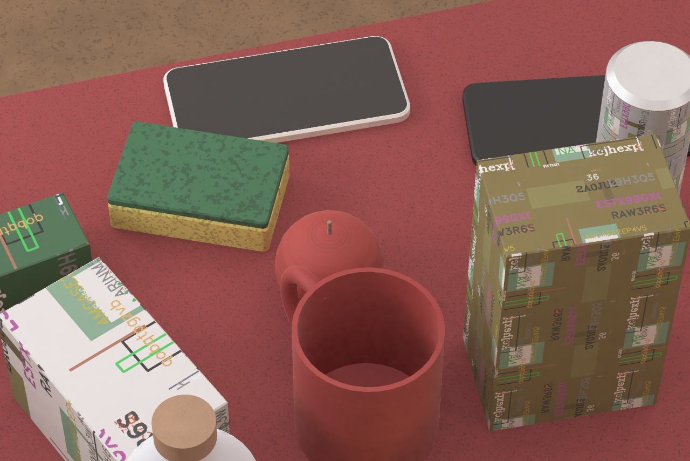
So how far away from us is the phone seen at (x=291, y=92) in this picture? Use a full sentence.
The phone seen at (x=291, y=92) is at a depth of 136.8 centimetres.

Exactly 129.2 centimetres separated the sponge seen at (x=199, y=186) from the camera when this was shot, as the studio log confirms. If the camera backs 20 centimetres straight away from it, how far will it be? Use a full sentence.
Going by the figure you gave, it's 149.2 centimetres.

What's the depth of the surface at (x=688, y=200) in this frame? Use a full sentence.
Along the camera's viewing axis, the surface at (x=688, y=200) is 132.4 centimetres out.

